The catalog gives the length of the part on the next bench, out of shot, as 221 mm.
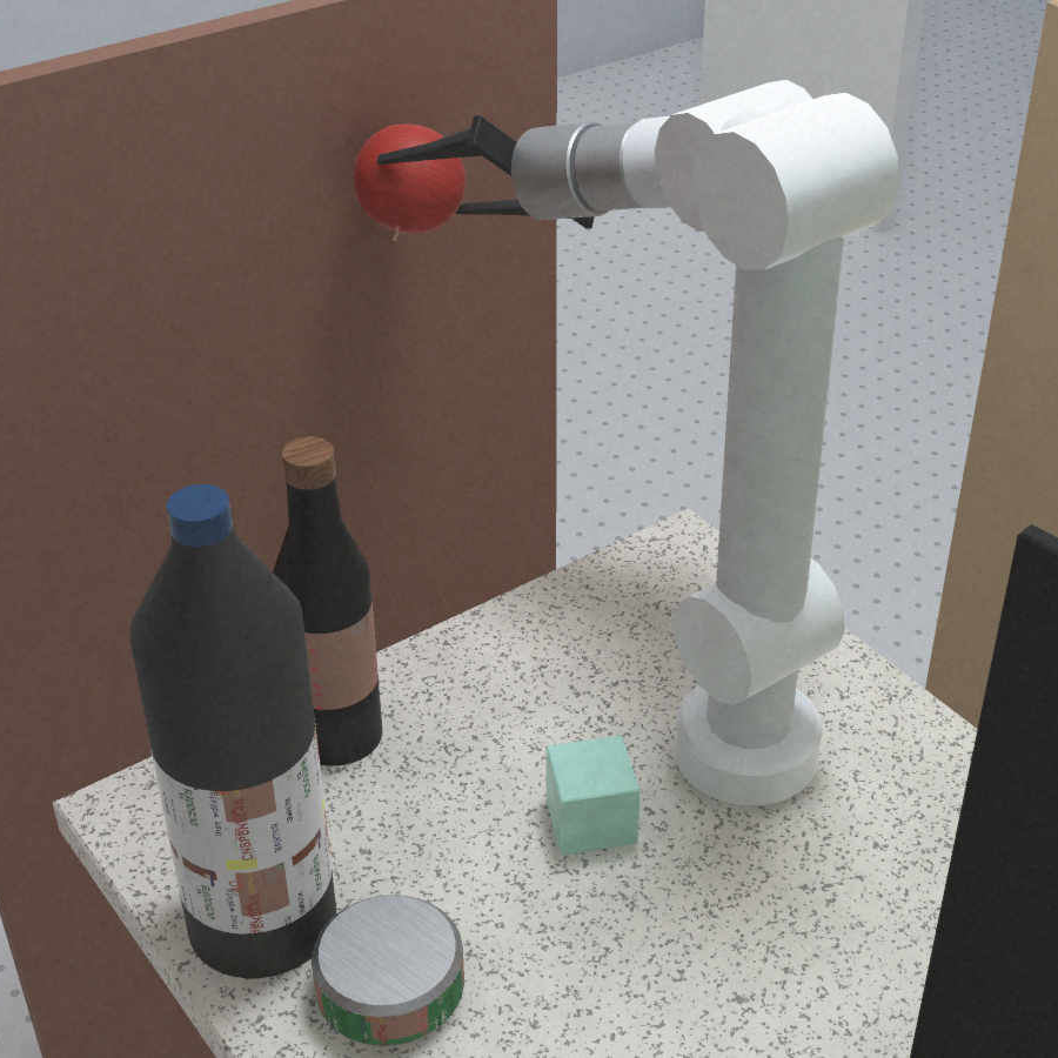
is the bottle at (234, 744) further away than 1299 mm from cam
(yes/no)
No.
